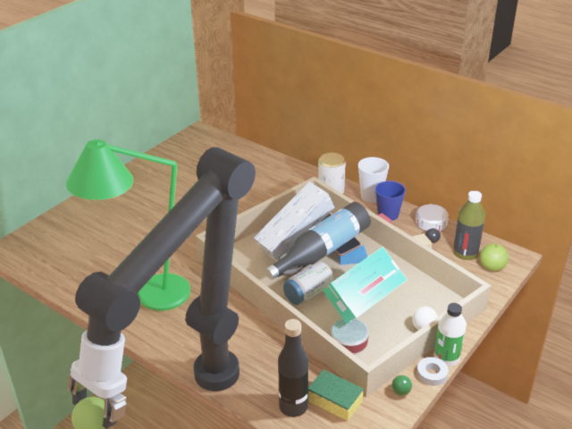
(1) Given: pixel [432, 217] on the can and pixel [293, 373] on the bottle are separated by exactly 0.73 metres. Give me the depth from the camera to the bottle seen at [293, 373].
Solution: 1.5 metres
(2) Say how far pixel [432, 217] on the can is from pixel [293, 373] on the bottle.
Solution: 0.73 metres
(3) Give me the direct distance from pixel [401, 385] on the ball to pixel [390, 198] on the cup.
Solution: 0.6 metres
